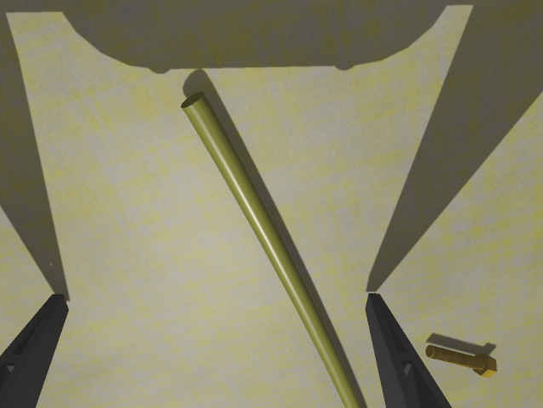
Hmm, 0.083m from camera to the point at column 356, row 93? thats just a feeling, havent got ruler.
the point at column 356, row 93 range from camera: 0.095m.
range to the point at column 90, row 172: 0.102m.
